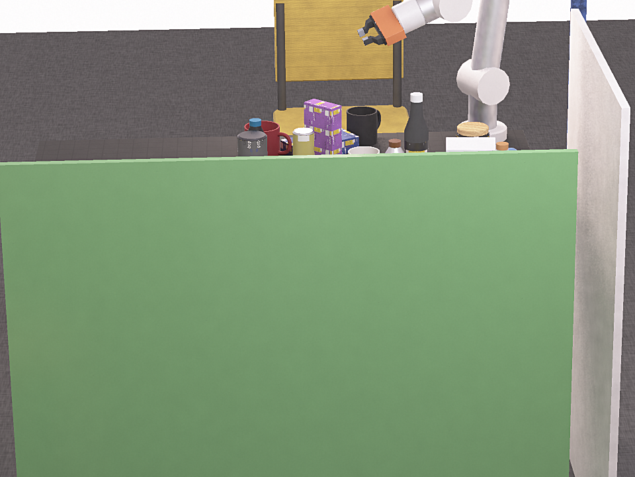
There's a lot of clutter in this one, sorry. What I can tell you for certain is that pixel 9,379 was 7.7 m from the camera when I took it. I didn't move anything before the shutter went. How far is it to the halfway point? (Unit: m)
3.85
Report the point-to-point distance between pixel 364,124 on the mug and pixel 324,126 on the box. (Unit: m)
0.27
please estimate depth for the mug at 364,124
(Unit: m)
6.81
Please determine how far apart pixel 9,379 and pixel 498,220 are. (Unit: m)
2.34
